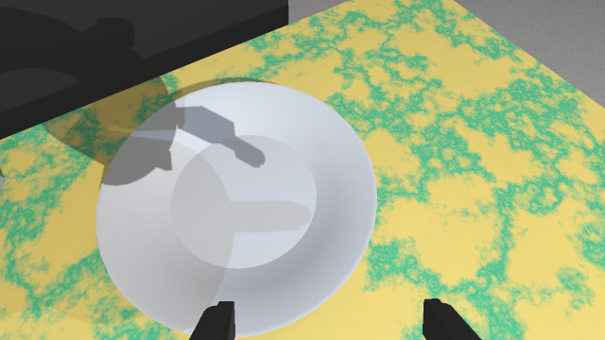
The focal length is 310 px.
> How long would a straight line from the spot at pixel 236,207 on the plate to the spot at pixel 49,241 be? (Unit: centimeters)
13.8 centimetres
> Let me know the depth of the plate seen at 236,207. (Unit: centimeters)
23.7 centimetres
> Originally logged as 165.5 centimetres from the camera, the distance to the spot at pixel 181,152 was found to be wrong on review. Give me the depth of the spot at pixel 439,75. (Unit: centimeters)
31.5 centimetres
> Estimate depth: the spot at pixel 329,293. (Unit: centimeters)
19 centimetres
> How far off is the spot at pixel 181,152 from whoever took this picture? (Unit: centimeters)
25.5 centimetres
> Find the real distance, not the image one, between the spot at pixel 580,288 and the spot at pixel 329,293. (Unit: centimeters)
18.4 centimetres
